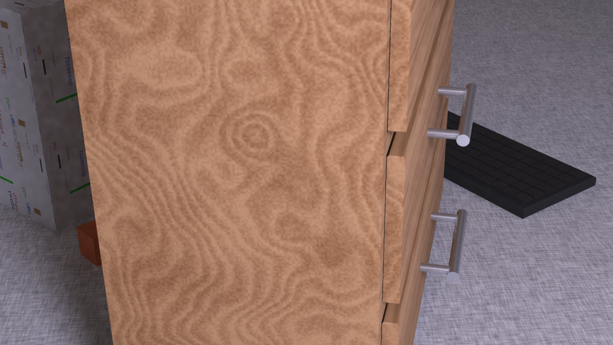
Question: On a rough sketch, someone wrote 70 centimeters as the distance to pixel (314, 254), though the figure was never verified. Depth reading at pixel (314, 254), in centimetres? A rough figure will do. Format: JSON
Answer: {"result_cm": 61}

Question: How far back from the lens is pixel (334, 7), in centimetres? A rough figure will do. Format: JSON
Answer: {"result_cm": 53}

